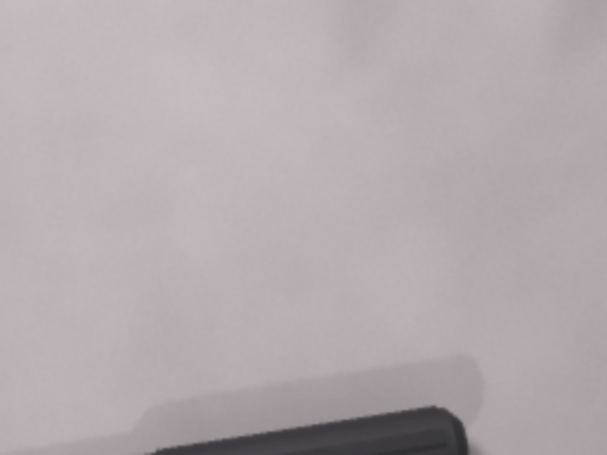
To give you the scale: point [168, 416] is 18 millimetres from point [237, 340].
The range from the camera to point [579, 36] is 195 millimetres.
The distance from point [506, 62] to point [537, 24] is 9 millimetres.
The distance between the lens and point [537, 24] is 194 millimetres.
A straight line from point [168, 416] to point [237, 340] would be 18 millimetres long.
